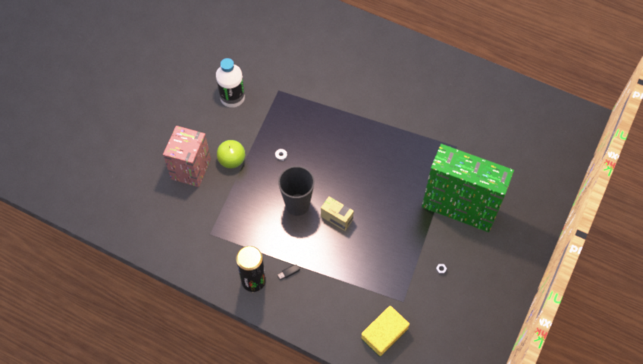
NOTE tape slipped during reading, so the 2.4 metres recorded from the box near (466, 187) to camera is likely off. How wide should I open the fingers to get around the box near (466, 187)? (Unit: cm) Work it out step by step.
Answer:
Distance from the camera ≈ 175.1 cm
Opposite edges: (429, 174), (501, 201)
Apparent size = √((501 − 429)² + (201 − 174)²) = 77 px
Focal length ≈ 840 px
True size = distance from the camera × apparent size ÷ focal length = 175.1 × 77 ÷ 840 = 16.1 cm
